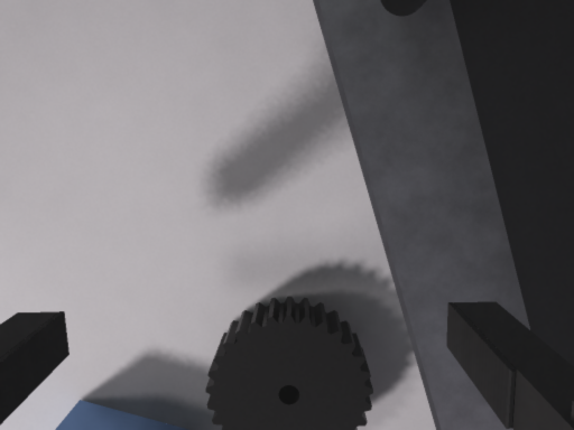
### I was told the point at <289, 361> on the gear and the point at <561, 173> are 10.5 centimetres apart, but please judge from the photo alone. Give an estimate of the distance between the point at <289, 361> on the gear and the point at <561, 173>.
Around 68.2 centimetres, point to point.

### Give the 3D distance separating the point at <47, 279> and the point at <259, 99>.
Roughly 9.8 centimetres in a straight line.

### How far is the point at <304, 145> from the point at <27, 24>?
Close to 9.8 centimetres.

